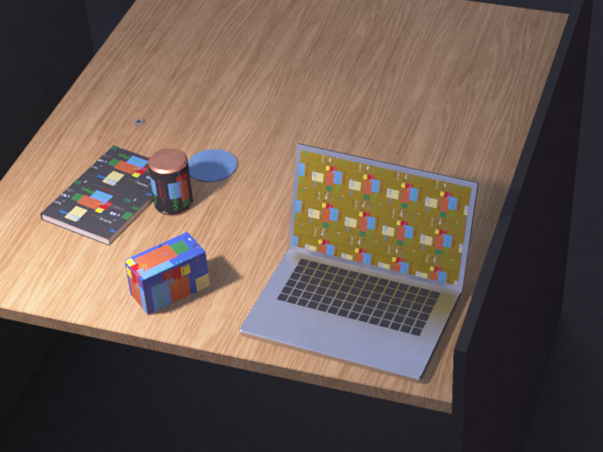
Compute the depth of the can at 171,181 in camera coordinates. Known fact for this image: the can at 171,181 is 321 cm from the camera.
321 cm

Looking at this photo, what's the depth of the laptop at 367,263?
about 309 cm

